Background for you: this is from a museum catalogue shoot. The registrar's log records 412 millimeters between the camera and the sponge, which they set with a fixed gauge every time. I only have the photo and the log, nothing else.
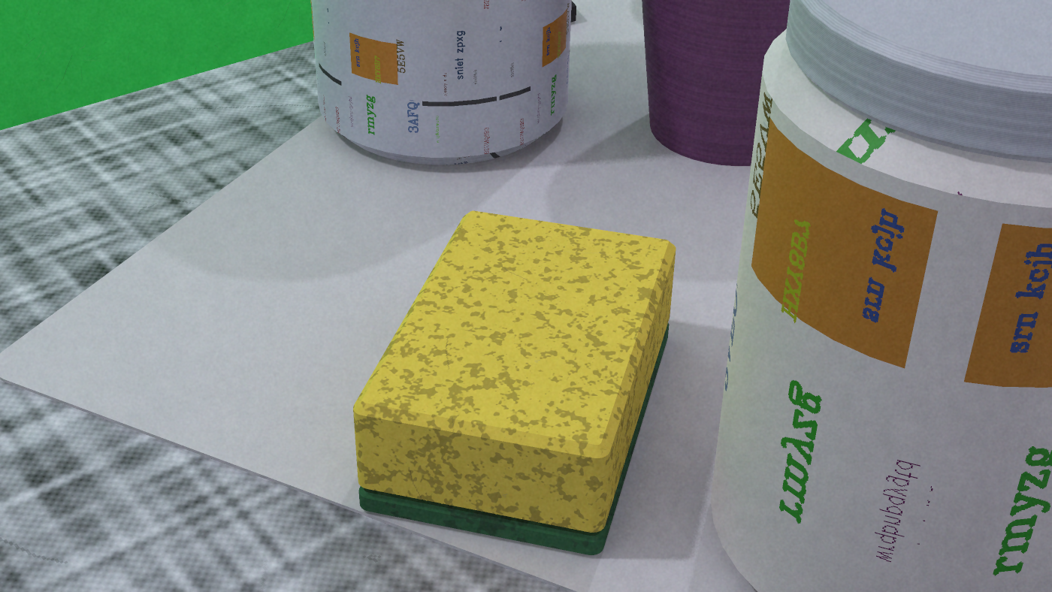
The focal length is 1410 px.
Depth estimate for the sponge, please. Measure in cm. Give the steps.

Distance = 41.2 cm (from the question)
There's nothing to calculate: the depth is 41.2 cm.
